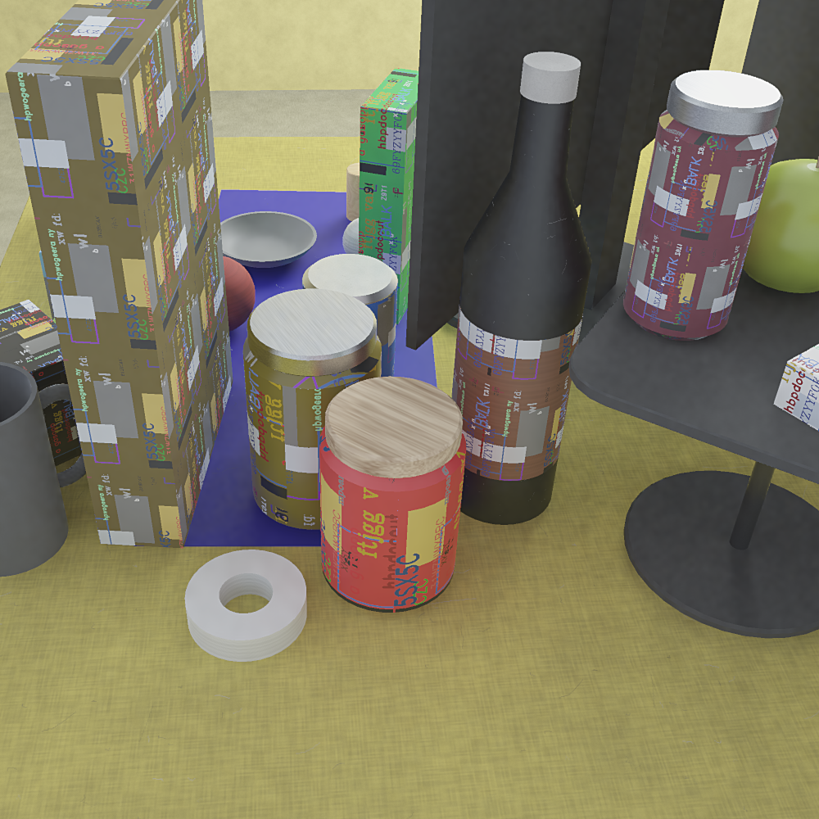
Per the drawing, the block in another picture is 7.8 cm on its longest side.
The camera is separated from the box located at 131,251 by 52.7 cm.
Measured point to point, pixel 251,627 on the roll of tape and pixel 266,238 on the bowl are 49.3 cm apart.
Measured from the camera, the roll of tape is 58.8 cm away.
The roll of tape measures 7.1 cm across.
